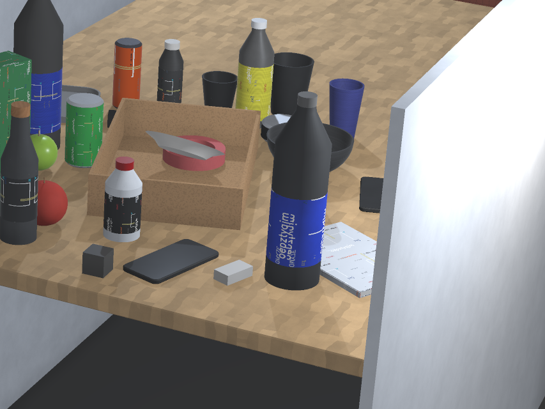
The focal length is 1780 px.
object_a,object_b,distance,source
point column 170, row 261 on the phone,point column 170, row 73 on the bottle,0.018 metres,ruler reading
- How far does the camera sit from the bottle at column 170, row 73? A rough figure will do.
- 3.5 metres.
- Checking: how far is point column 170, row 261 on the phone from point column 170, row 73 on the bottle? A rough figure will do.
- 0.018 metres can't be right. It looks like about 0.7 metres.
